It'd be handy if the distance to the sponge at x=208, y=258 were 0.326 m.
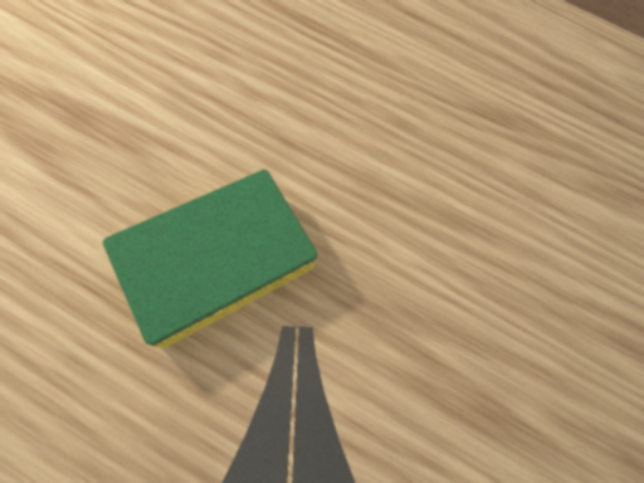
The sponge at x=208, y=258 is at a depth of 0.195 m.
